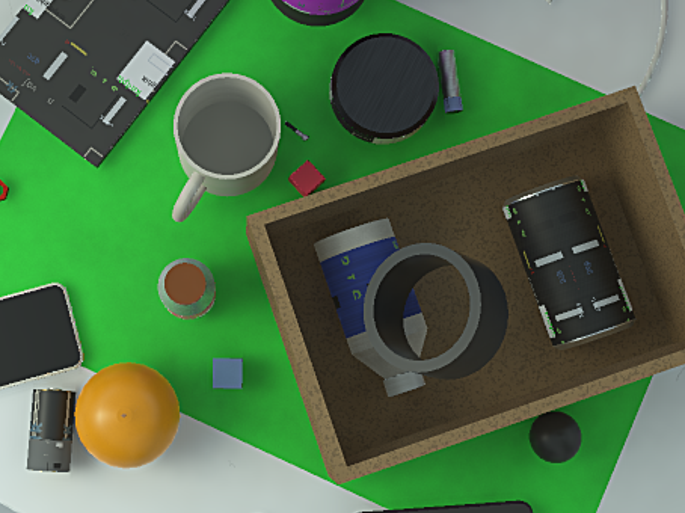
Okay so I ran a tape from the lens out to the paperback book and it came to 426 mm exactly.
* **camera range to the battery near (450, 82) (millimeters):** 1263
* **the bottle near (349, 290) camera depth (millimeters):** 1199
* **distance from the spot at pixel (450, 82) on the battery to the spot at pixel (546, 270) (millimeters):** 173
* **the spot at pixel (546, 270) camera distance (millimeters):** 1208
